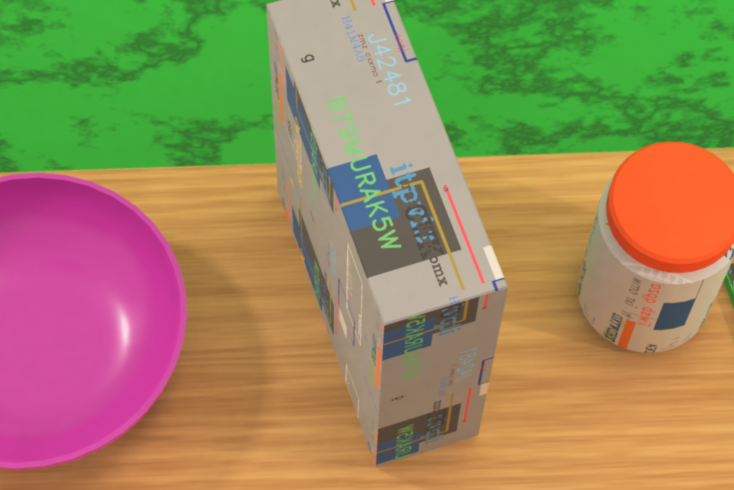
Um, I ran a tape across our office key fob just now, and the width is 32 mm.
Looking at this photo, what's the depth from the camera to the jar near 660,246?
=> 947 mm
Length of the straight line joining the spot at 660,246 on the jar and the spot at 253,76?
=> 552 mm
